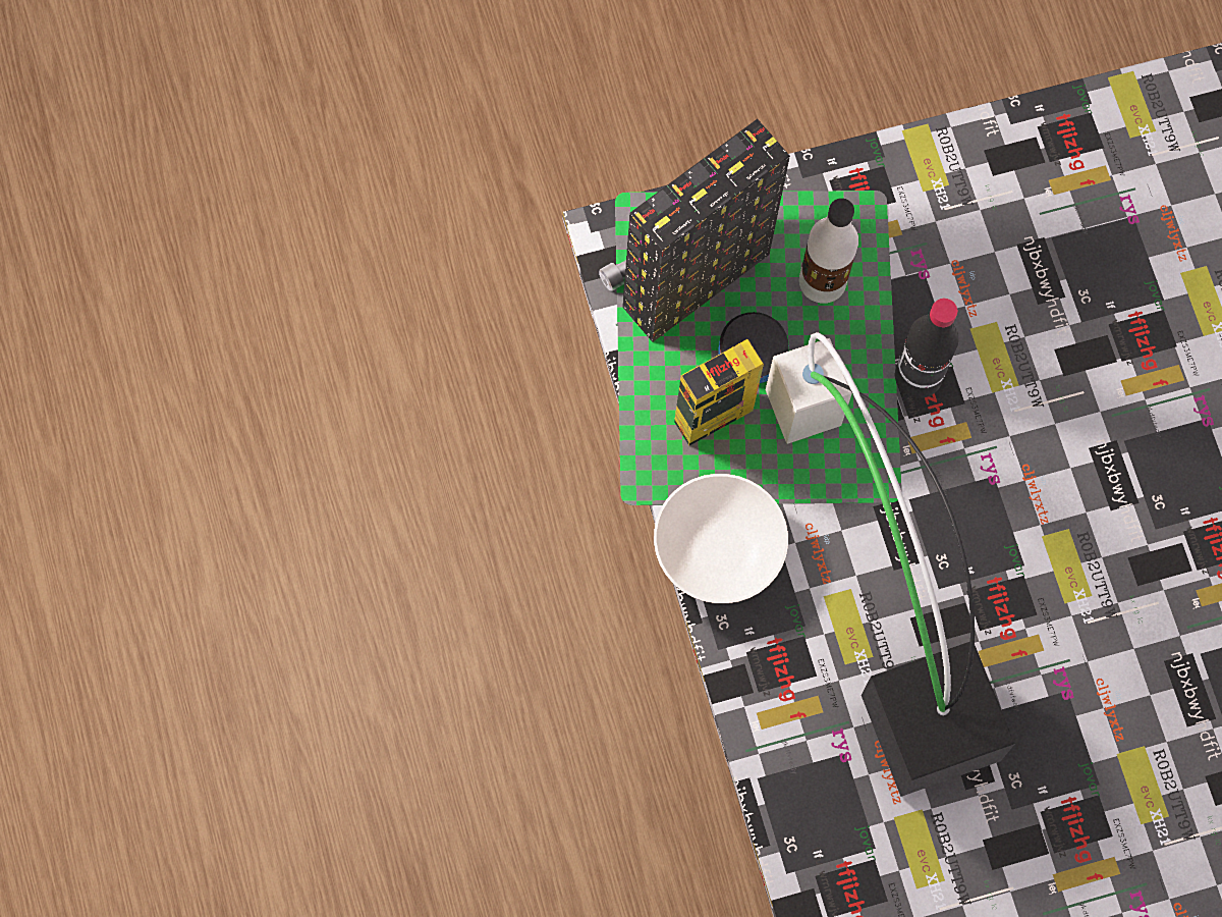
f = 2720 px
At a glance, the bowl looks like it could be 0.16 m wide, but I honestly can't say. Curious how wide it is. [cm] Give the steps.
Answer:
Depth ≈ 327.7 cm
Edges: (654, 538), (787, 538)
Apparent size = 787 - 654 = 133 px
True size = depth · apparent size / focal length = 327.7 · 133 / 2720 = 16.0 cm
